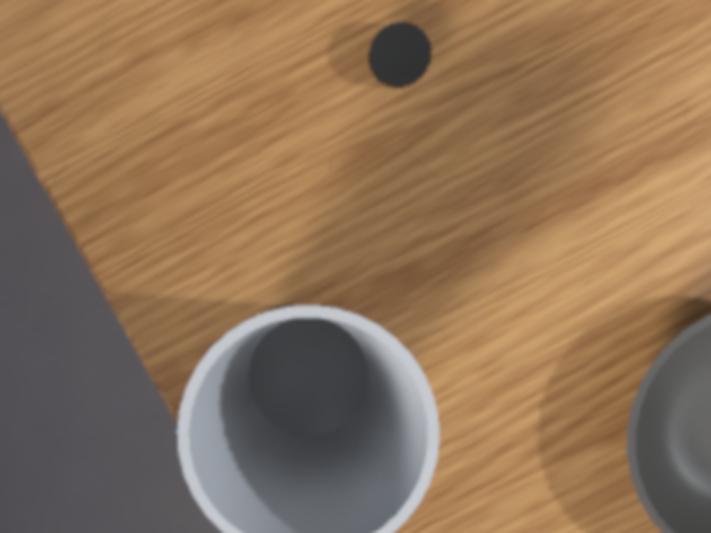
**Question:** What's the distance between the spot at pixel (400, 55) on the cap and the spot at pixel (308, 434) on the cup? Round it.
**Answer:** Around 14 centimeters, point to point.

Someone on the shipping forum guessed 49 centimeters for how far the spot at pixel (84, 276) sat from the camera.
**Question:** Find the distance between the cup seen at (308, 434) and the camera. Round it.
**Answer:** It's 41 centimeters away.

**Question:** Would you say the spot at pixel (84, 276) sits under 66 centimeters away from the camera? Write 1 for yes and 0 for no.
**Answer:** 0

